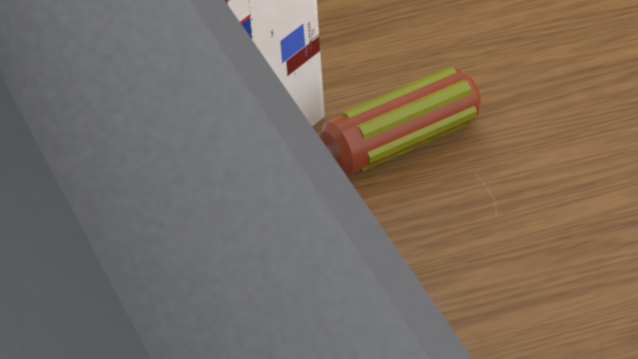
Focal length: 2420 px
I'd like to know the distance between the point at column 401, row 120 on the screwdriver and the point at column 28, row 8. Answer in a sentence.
The Euclidean distance from the point at column 401, row 120 on the screwdriver to the point at column 28, row 8 measures 0.154 m.

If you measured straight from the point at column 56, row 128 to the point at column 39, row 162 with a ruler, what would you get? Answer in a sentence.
Taking depth into account, the point at column 56, row 128 and the point at column 39, row 162 are 0.047 m apart.

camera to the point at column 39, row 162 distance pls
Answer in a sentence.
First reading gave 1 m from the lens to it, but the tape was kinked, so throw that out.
Seen from the camera, the point at column 39, row 162 lies at a depth of 0.98 m.

